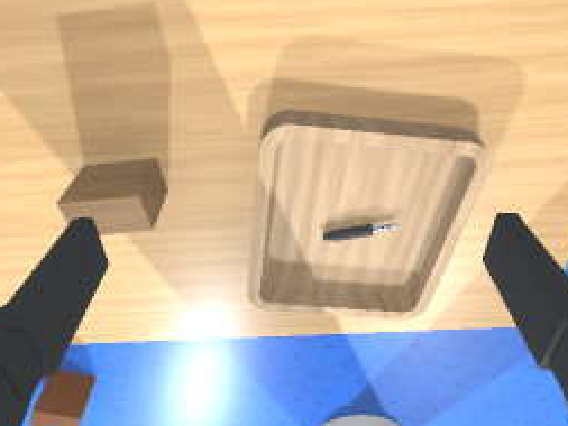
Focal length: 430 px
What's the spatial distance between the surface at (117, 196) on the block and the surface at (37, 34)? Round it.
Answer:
About 0.08 meters
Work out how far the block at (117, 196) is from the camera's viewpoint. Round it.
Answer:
About 0.2 meters
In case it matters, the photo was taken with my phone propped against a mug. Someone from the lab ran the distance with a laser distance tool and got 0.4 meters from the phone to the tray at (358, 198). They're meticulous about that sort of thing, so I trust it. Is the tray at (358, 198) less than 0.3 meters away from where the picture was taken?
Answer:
No
